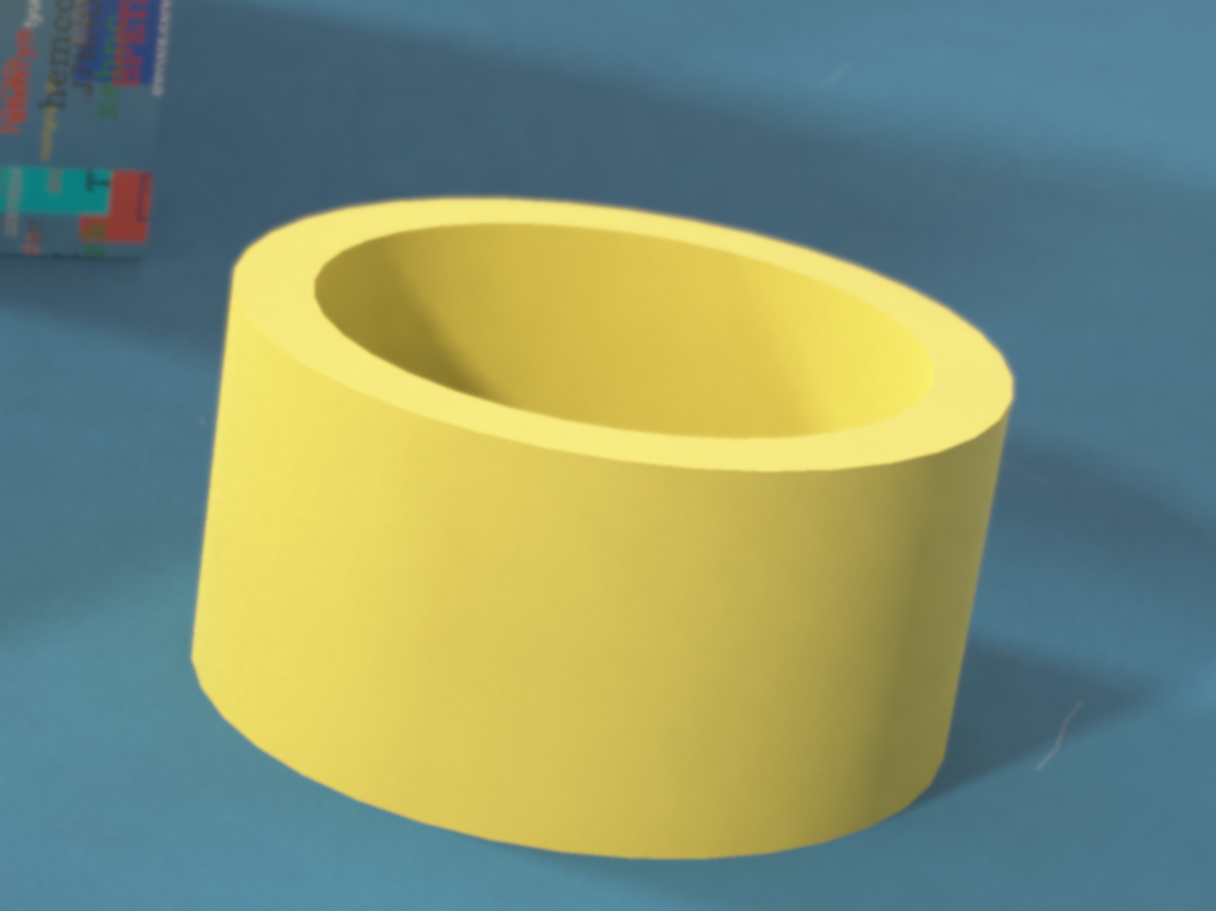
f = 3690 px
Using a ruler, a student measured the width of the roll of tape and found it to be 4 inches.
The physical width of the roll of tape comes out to 4 inches.
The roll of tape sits 17.7 inches from the camera.
